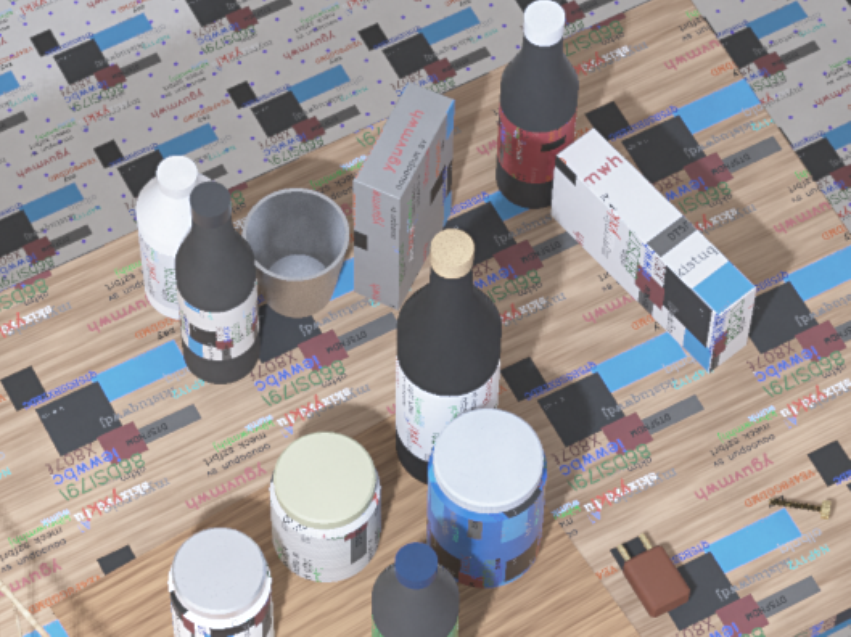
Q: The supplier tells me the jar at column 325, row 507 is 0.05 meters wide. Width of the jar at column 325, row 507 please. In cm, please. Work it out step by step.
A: Actual size = 5.0 cm (from the question)
No estimate is needed, so the answer is 5.0 cm.
